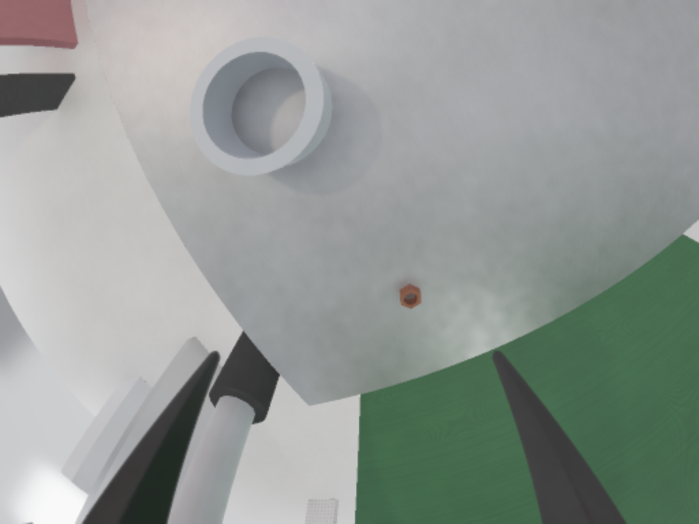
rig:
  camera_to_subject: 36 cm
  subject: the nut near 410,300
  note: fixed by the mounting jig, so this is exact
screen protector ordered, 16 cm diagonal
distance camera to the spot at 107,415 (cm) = 165
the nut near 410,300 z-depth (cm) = 36
